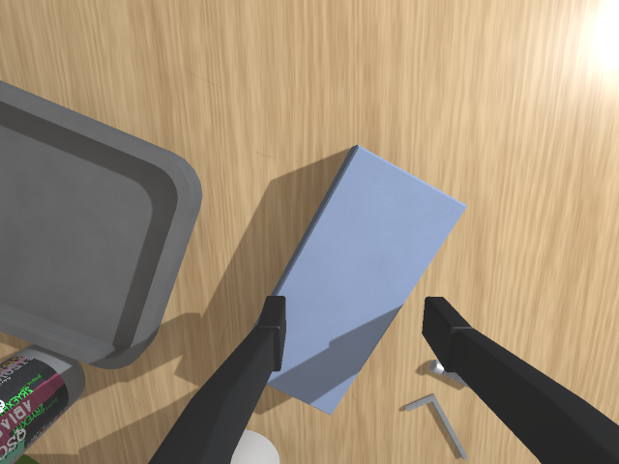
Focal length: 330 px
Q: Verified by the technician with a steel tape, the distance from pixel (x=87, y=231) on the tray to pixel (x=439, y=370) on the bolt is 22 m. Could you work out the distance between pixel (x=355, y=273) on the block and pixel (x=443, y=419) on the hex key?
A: That's roughly 12.9 cm.
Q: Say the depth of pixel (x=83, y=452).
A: Looks like 22.9 cm.
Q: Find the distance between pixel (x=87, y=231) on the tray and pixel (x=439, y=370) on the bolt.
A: 22 m can't be right. It looks like about 22.5 cm.
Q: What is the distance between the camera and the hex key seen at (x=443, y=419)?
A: About 21.1 cm from the camera.
